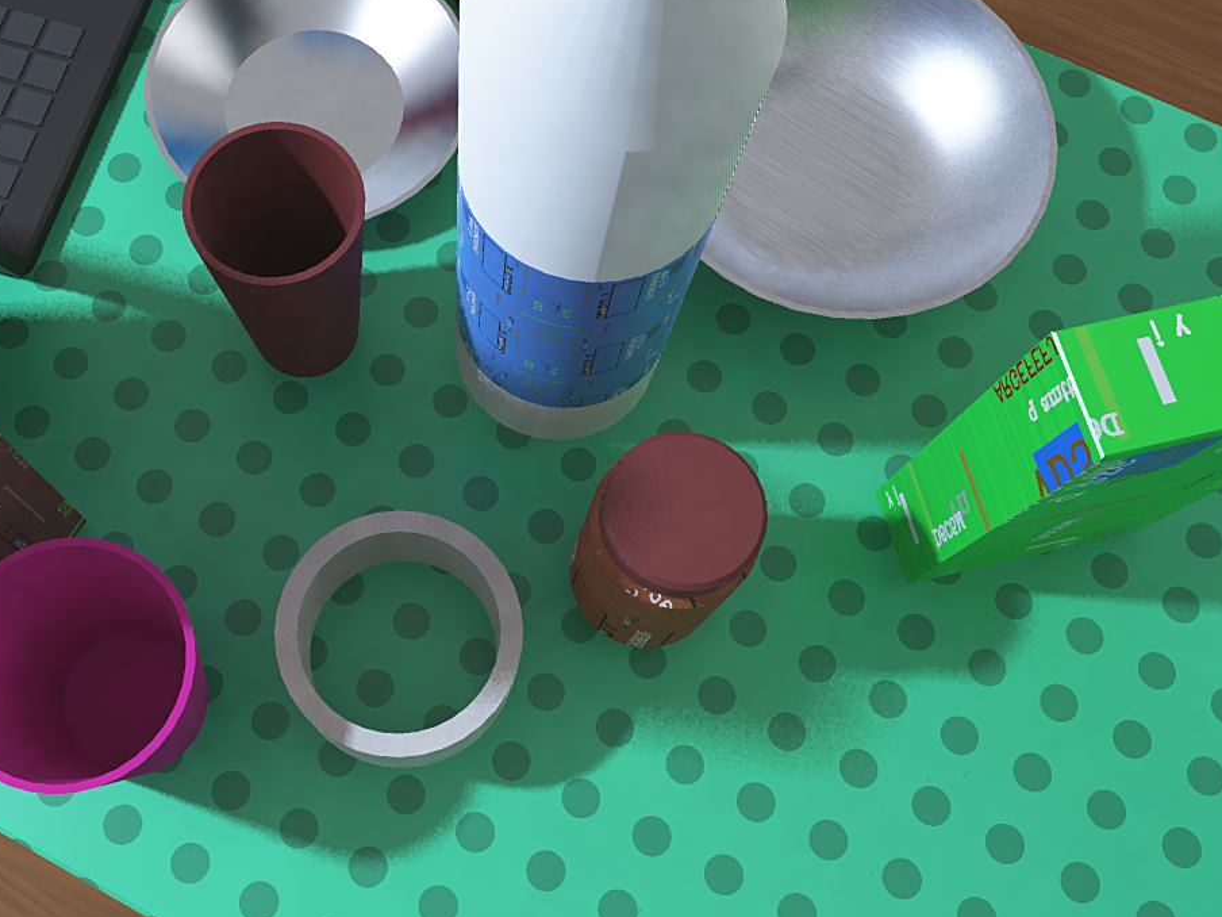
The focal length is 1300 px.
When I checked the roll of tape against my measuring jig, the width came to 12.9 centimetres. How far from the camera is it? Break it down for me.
Physical size ≈ 12.9 cm (from the question)
Endpoints: (312, 547), (490, 725)
Apparent size = sqrt((490 - 312)^2 + (725 - 547)^2) = 252 px
Depth = focal length * physical size / apparent size = 1300 * 12.9 / 252 = 66.5 cm
